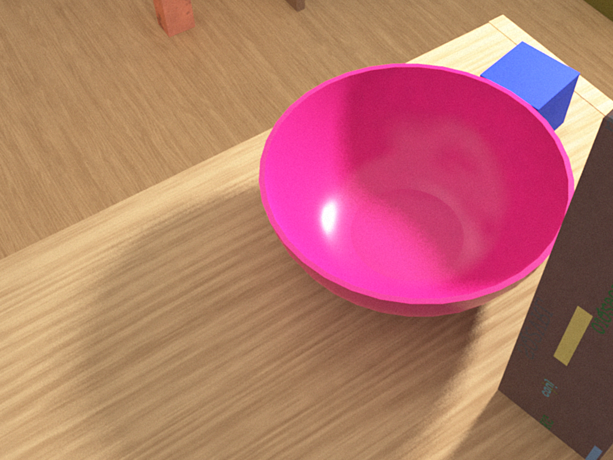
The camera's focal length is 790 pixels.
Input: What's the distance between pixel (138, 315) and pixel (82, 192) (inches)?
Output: Roughly 72.7 inches in a straight line.
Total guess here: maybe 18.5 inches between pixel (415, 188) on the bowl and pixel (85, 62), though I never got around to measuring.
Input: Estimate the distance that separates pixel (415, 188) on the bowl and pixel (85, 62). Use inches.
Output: Close to 87.9 inches.
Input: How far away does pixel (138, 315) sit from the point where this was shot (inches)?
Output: Pixel (138, 315) sits about 16.9 inches away.
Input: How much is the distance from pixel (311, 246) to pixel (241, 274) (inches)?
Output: I get 1.7 inches.
